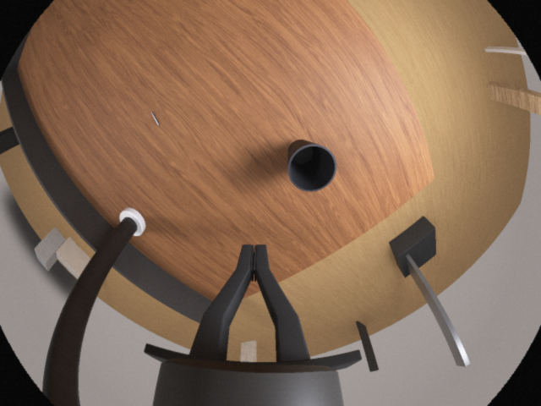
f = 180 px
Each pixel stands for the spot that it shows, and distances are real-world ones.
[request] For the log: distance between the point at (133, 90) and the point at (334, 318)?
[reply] About 298.3 cm.
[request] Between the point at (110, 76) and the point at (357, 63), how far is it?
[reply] About 56 cm.
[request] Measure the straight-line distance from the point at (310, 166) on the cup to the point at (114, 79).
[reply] About 50.6 cm.
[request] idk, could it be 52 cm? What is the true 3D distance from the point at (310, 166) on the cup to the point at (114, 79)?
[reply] About 50.6 cm.
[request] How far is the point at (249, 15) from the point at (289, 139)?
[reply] About 27.7 cm.
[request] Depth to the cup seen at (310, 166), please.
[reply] About 35.5 cm.
